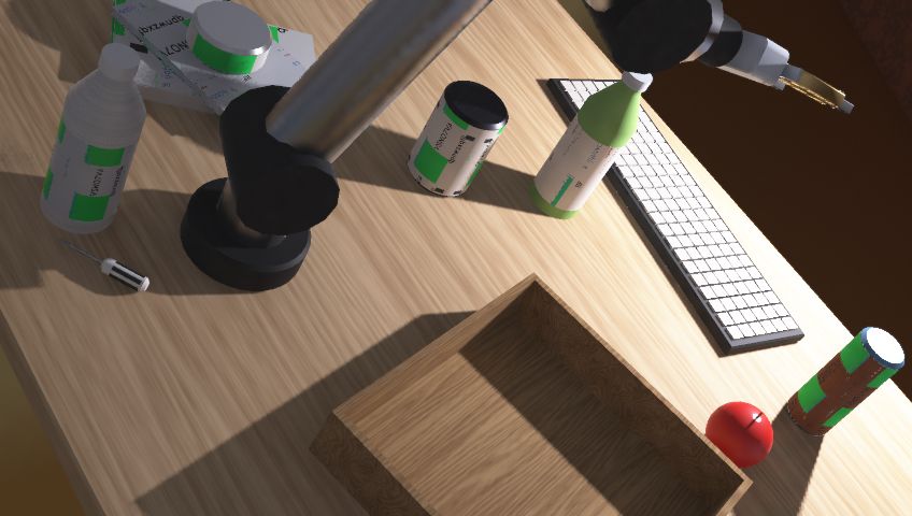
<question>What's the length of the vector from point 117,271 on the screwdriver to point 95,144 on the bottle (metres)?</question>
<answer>0.114</answer>
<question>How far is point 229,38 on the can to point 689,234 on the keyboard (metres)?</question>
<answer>0.584</answer>
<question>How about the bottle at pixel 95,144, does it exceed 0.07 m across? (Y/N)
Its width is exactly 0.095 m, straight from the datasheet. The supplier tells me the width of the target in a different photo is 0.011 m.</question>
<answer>Y</answer>
